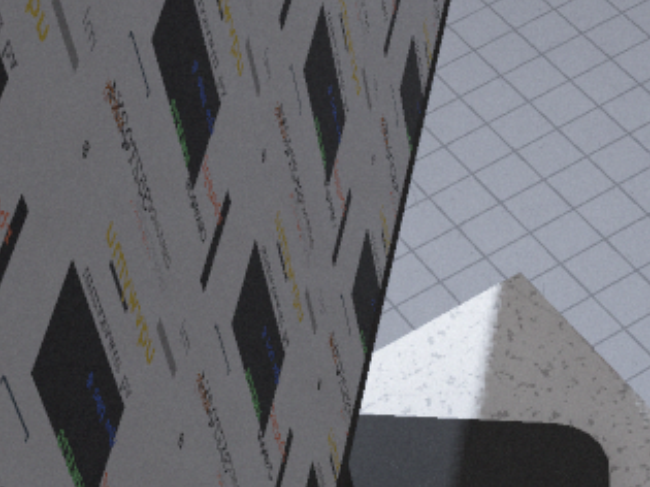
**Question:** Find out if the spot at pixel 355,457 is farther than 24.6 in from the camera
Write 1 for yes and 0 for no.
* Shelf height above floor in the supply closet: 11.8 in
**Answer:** 1

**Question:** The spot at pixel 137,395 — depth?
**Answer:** 20.3 in.

